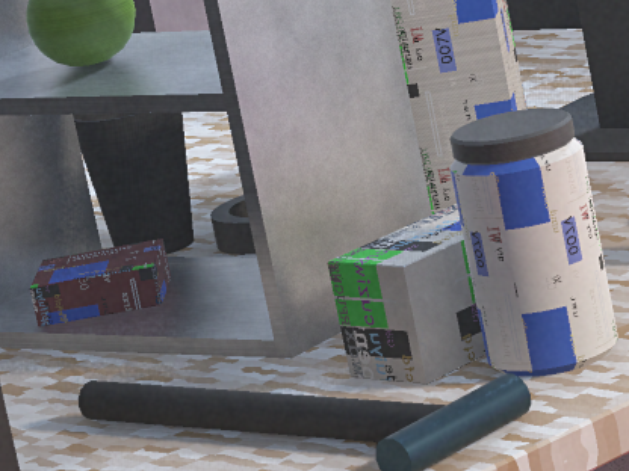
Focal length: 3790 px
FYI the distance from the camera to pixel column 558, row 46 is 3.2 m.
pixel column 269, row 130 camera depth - 2.4 m
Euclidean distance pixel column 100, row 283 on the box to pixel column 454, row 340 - 0.3 m
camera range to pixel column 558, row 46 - 3.2 m
